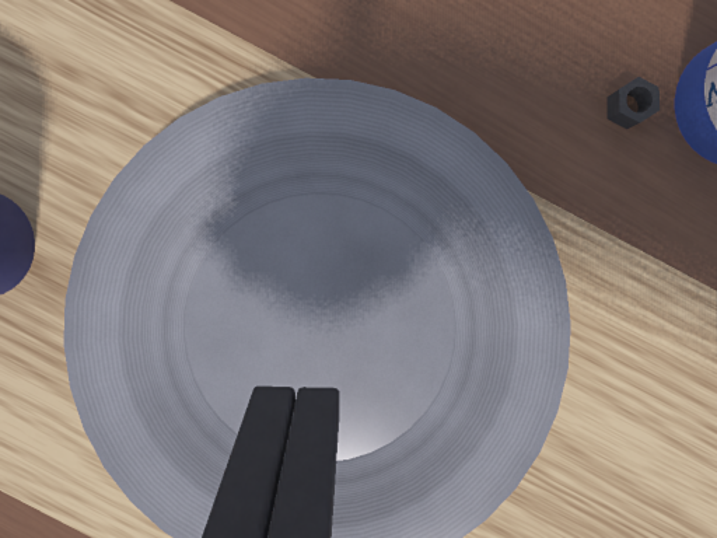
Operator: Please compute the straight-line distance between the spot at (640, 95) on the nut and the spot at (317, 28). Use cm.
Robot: 13.8 cm.
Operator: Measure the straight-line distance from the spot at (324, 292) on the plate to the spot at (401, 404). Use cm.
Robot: 5.7 cm.
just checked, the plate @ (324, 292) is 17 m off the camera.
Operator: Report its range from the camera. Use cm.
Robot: About 16.9 cm, going by the photo. Is 17 m a typo?
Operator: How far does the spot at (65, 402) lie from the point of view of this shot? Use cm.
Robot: 17.4 cm.
